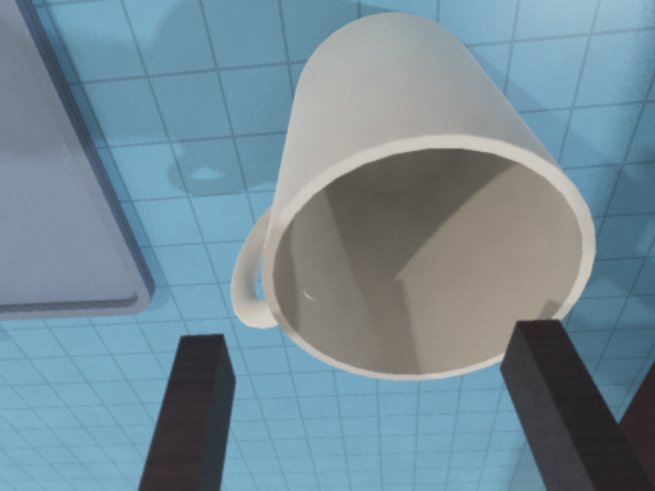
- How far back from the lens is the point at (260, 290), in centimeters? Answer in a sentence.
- The camera is separated from the point at (260, 290) by 28.3 cm.
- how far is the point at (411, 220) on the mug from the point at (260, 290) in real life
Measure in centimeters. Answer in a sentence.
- The vector from the point at (411, 220) on the mug to the point at (260, 290) has a length of 11.7 cm.
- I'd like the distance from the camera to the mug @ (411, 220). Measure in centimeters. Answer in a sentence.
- Relative to the camera, the mug @ (411, 220) sits at a depth of 20.9 cm.
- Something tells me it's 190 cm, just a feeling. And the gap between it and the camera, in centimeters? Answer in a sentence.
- Seen from the camera, the mug @ (411, 220) lies at a depth of 20.9 cm.
